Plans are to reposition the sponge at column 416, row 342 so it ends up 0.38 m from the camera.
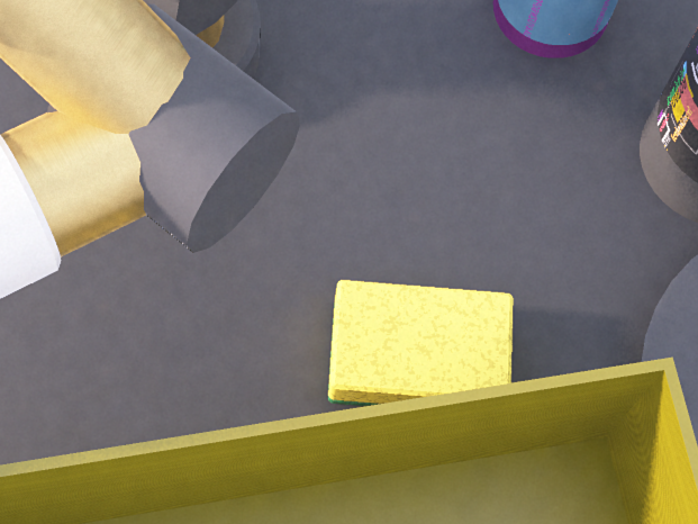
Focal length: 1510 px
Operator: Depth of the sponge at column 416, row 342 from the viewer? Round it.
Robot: 0.79 m
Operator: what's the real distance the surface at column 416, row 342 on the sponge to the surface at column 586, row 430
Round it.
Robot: 0.1 m
